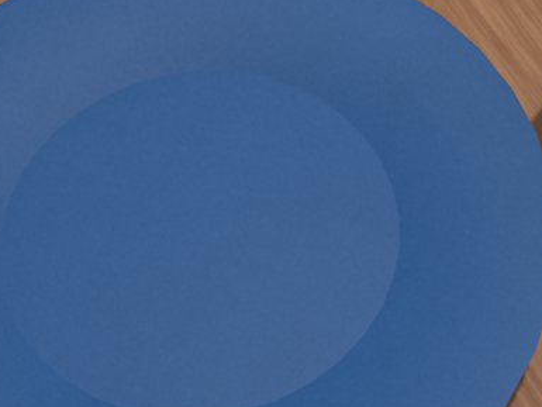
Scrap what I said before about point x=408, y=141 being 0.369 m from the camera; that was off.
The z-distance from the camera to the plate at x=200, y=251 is 0.351 m.
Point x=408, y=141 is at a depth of 0.364 m.
